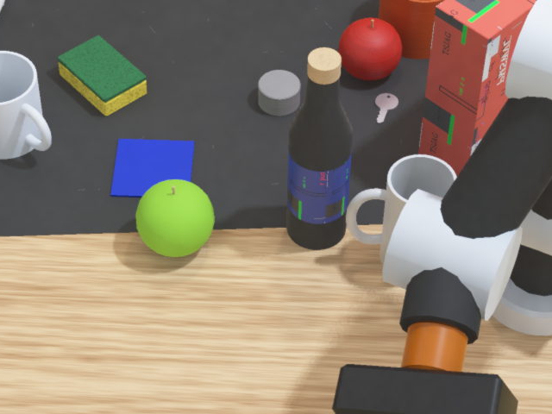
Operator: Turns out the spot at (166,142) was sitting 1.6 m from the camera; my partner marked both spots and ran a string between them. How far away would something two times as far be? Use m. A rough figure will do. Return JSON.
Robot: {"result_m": 3.2}
